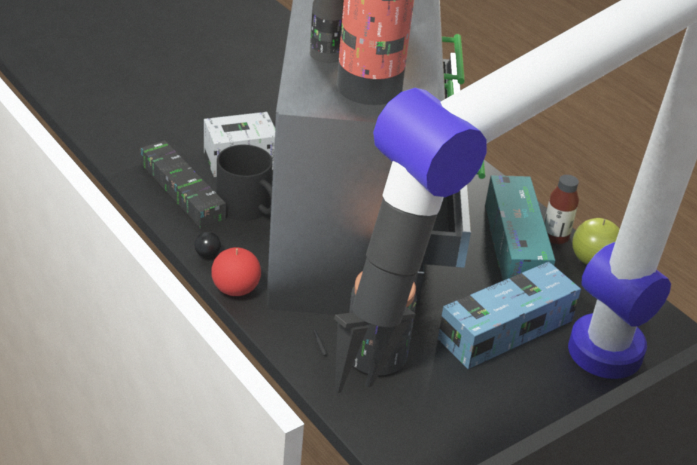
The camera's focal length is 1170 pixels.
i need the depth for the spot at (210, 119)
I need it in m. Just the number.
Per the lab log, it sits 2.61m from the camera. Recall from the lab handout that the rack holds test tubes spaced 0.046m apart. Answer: 2.61
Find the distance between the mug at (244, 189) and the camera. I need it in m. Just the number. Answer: 2.43
